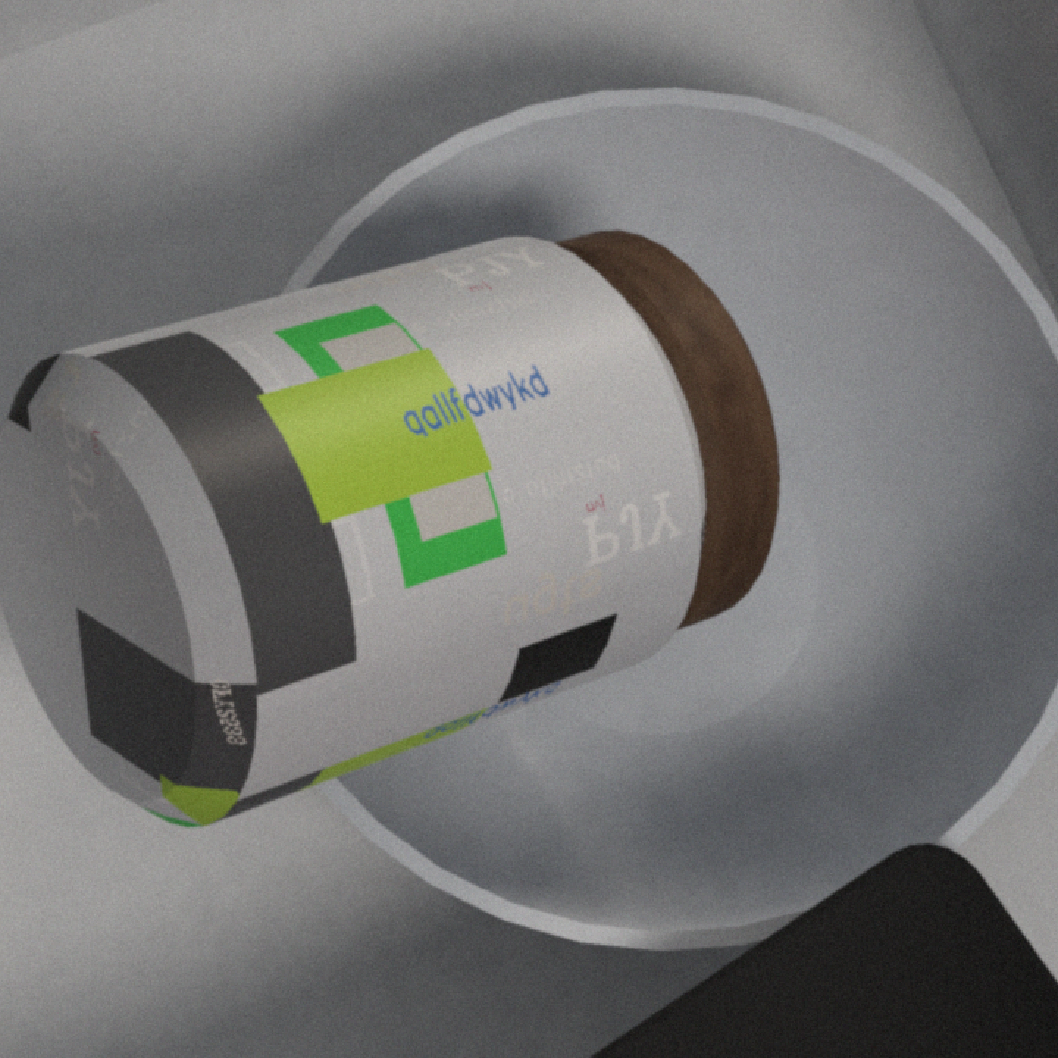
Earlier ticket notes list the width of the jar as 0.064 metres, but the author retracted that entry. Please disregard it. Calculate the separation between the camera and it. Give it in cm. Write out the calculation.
Real size ≈ 6.9 cm
Endpoints: (304, 289), (468, 727)
Size in pixels = √((468 − 304)² + (727 − 289)²) = 468 px
Focal length ≈ 3060 px
Depth = focal length × real size ÷ size in pixels = 3060 × 6.9 ÷ 468 = 45.1 cm
